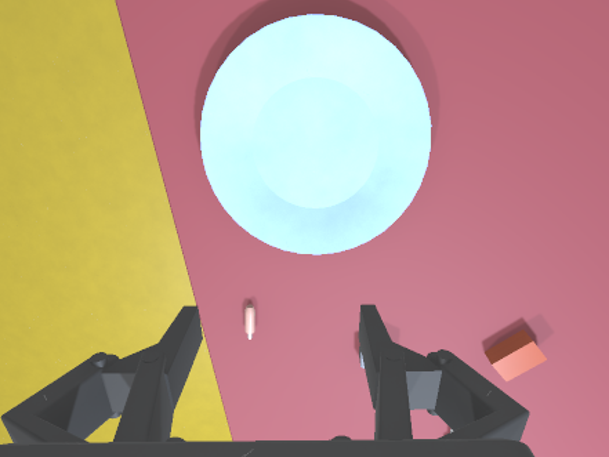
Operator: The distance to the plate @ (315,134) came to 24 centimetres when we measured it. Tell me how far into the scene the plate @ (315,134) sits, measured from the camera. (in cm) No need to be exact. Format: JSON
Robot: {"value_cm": 24}
